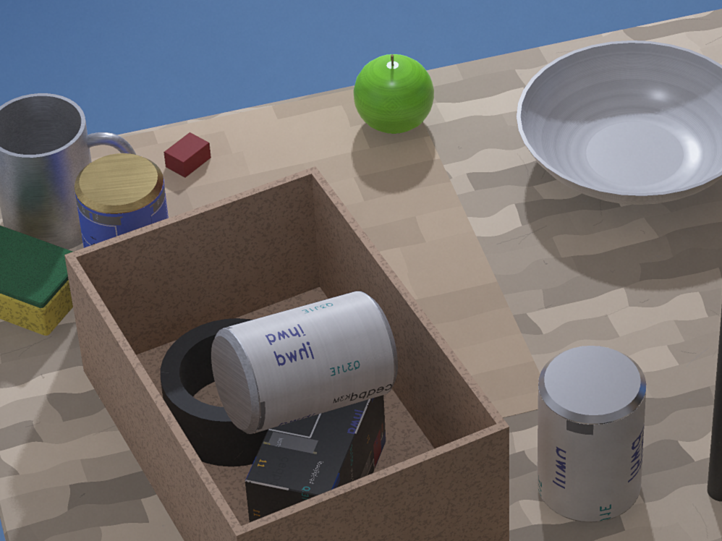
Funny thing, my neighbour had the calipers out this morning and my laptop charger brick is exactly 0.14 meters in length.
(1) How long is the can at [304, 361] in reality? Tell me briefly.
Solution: Approximately 0.13 meters.
